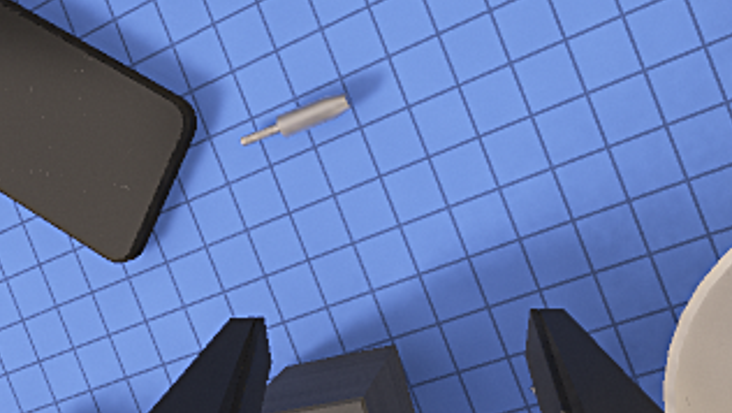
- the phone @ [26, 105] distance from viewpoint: 25 cm
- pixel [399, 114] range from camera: 22 cm
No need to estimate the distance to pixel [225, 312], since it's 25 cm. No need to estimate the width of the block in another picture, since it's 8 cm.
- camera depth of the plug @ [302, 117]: 22 cm
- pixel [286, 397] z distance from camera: 21 cm
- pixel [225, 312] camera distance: 25 cm
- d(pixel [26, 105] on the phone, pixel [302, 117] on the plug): 12 cm
